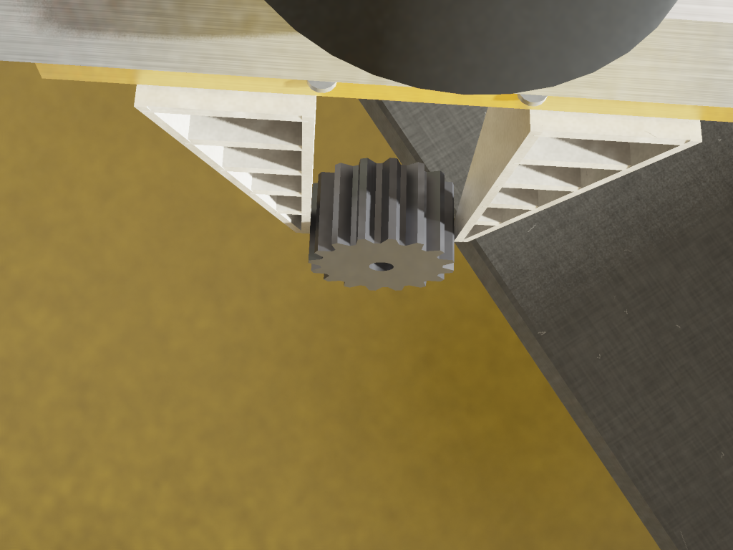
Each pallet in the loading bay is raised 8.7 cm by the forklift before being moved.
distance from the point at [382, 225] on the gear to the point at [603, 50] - 11 cm
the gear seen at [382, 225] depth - 21.6 cm
